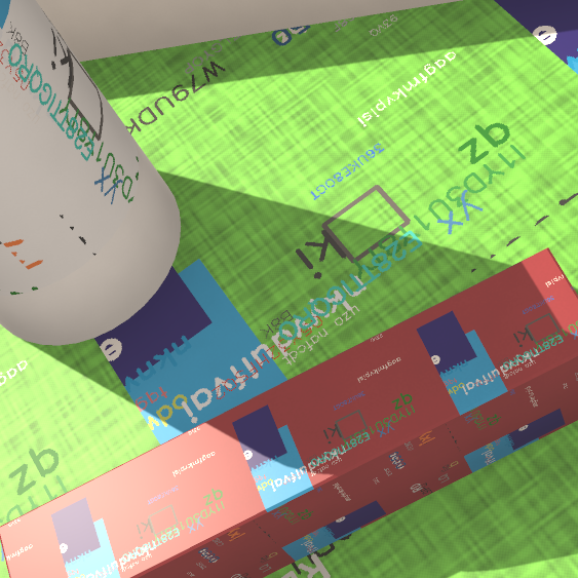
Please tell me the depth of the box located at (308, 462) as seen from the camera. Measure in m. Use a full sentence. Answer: The camera is separated from the box located at (308, 462) by 0.381m.
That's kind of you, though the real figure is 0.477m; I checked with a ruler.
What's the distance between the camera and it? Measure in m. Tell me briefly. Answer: The scene depth at the box located at (308, 462) is 0.477m.
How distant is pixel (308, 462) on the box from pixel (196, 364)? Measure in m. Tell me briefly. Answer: From pixel (308, 462) on the box to pixel (196, 364) it is 0.121m.
